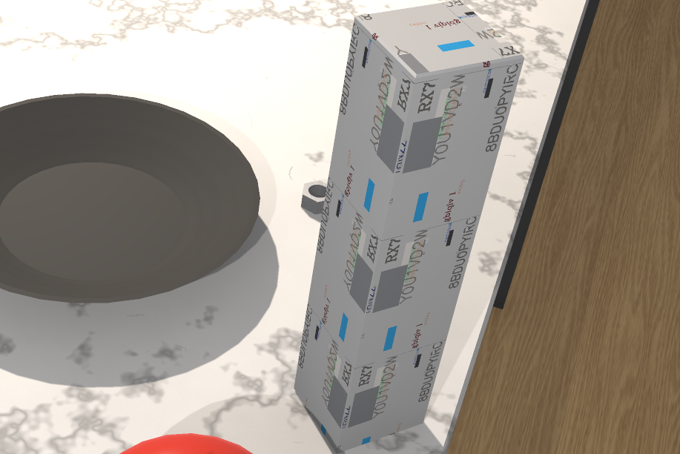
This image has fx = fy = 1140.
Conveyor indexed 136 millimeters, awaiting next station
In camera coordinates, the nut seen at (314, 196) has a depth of 586 millimeters.
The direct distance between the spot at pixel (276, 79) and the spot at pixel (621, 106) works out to 1383 millimeters.
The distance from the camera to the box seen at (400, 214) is 392 millimeters.
